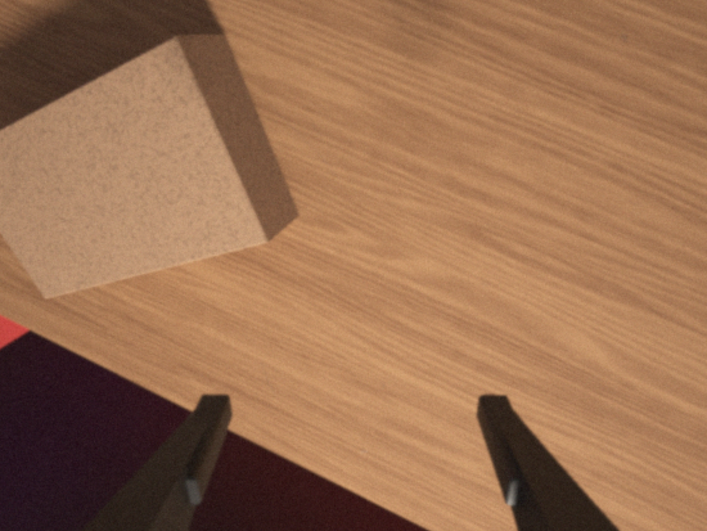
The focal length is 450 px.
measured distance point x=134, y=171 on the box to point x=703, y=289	9.9 in
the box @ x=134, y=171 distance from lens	8.1 in
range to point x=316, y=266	9.5 in
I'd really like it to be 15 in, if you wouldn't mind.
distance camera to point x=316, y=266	9.5 in
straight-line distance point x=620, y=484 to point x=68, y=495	24.6 in
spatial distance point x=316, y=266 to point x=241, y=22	4.6 in
